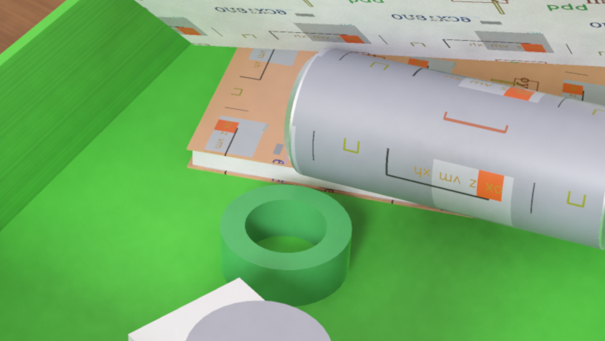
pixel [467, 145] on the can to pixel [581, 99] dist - 0.132 metres
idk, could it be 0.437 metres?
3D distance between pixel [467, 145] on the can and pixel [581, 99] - 0.132 metres
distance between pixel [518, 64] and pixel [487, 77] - 0.019 metres
